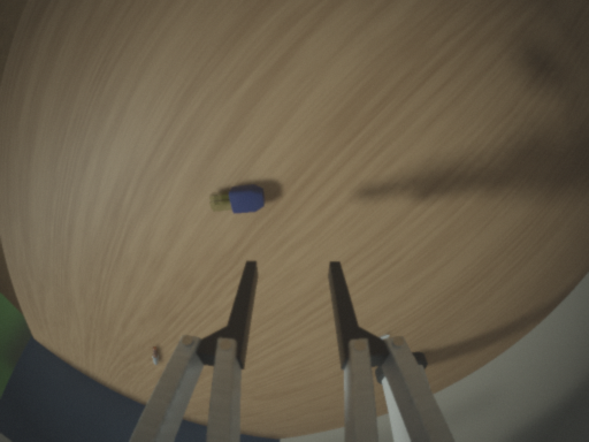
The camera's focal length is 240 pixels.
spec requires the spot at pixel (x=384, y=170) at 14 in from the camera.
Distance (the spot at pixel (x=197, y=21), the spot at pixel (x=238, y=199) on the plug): 4.7 in
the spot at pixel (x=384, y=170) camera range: 6.3 in
